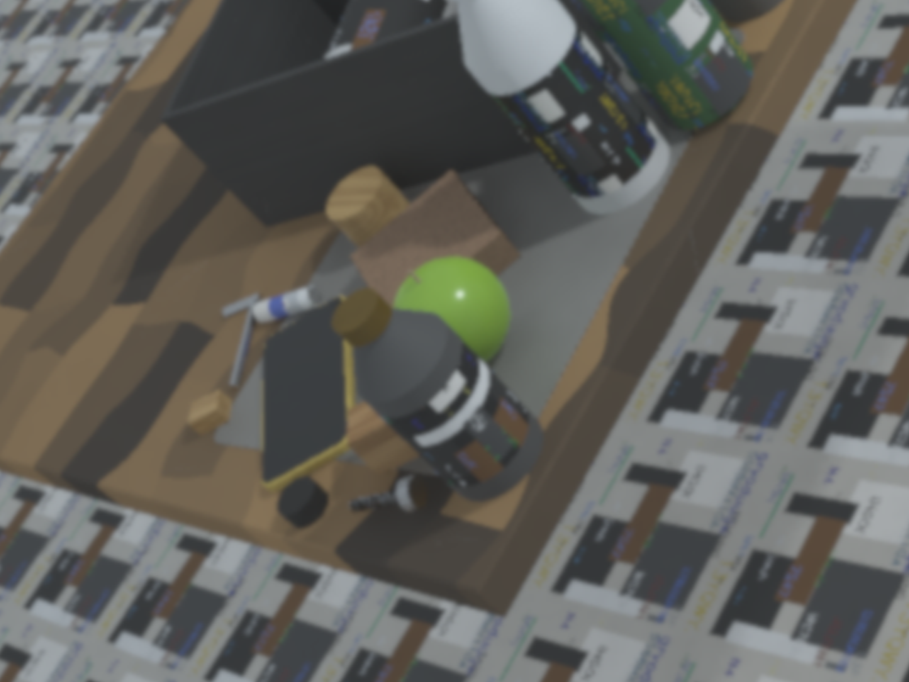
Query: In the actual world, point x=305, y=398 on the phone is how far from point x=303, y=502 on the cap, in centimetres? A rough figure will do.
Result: Approximately 10 cm
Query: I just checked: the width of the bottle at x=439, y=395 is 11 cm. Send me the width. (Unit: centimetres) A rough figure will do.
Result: 11 cm
